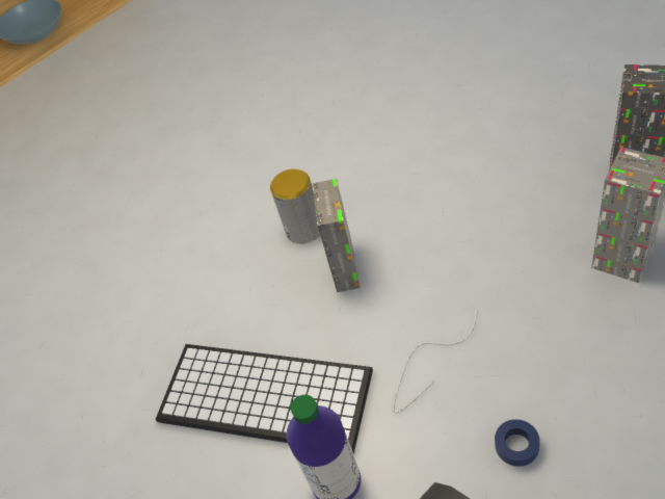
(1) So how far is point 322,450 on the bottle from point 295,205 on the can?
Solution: 451 millimetres
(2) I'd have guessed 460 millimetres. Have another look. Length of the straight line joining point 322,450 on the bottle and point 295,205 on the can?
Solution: 451 millimetres
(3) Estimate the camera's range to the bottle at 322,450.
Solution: 876 millimetres
